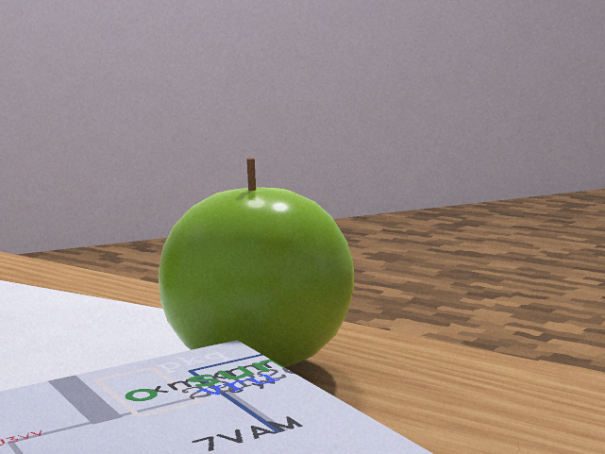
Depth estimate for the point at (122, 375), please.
29.2cm

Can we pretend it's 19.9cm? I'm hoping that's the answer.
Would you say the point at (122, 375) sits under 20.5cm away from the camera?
nope

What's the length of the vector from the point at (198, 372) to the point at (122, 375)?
2.1cm

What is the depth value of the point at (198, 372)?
29.1cm

